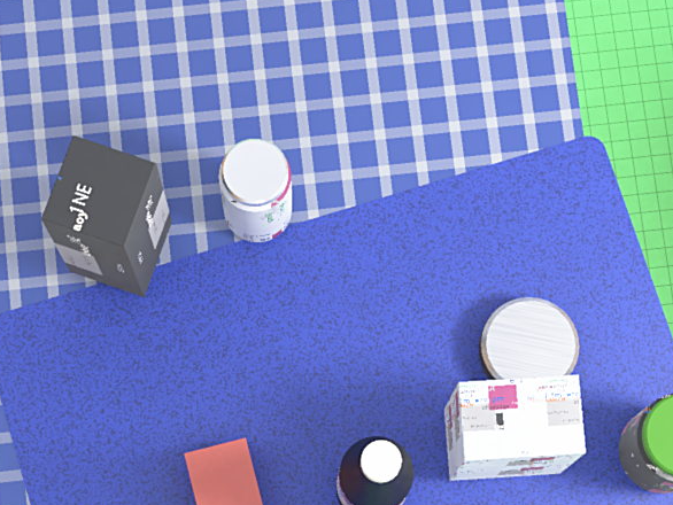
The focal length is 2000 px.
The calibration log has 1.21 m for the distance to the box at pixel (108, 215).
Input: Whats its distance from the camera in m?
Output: 1.21 m, as you mentioned.
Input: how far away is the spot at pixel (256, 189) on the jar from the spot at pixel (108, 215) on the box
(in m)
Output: I get 0.11 m.
